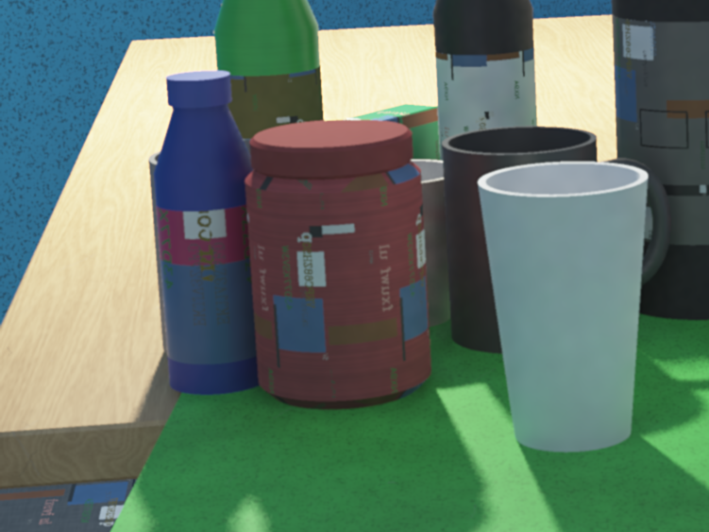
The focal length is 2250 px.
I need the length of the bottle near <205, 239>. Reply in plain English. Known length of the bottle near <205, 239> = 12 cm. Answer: It's 12 cm long.
